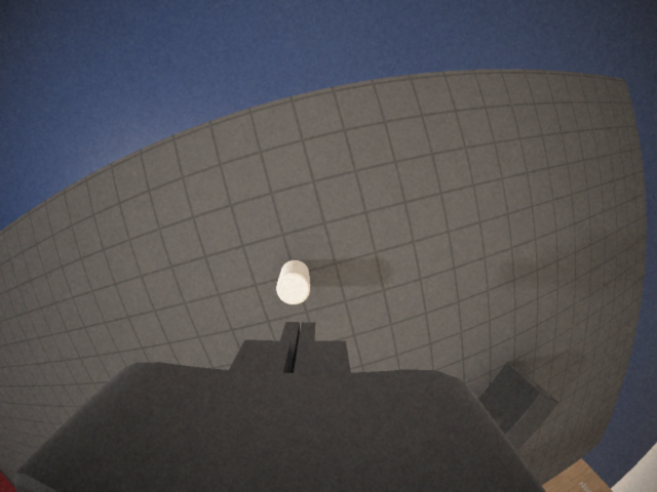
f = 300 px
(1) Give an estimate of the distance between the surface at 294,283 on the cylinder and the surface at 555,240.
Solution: 25.4 cm.
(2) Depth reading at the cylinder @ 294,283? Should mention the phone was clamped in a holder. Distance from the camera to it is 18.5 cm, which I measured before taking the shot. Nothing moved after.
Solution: 18.5 cm.
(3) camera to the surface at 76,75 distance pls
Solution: 68.4 cm.
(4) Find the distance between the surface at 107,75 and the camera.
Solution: 70.4 cm.
